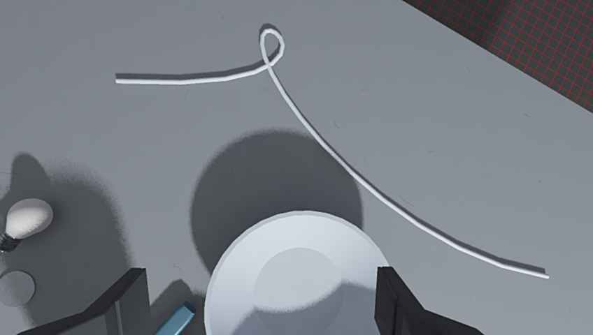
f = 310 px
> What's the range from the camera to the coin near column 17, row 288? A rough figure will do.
It's about 22 cm away.
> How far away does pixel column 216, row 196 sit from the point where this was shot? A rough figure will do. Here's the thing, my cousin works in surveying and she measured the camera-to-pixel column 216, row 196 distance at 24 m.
24 m can't be right. It looks like about 24 cm.
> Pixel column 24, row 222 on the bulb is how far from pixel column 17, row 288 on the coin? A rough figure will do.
6 cm
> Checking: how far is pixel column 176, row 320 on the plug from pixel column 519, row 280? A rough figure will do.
approx 27 cm
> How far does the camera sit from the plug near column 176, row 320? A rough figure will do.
22 cm, roughly.
